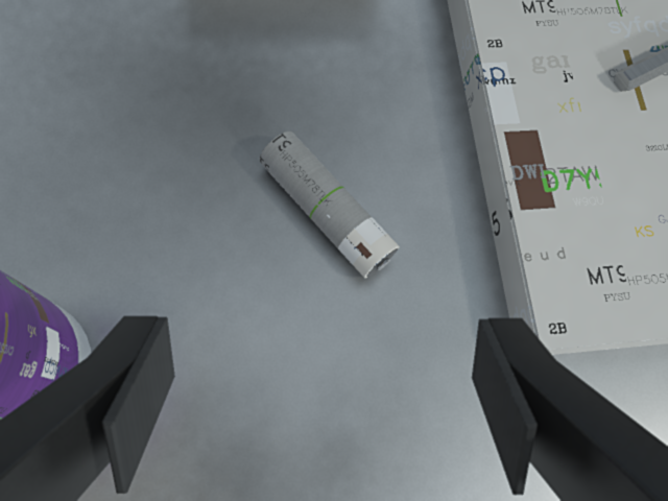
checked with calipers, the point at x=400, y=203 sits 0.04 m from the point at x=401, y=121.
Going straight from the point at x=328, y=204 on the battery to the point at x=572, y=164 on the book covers 0.102 m.
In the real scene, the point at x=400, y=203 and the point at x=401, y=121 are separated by 0.04 m, point to point.
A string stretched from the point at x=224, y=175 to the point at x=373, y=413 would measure 0.115 m.
